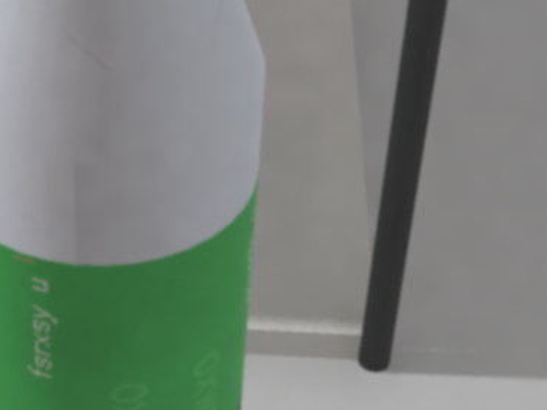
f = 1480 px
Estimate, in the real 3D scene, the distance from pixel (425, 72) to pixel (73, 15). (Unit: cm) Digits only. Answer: 12.5
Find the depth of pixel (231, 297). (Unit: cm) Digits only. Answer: 28.5
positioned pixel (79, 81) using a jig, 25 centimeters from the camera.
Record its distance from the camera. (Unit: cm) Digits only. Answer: 25
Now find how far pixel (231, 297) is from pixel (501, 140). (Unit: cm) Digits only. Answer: 23.4
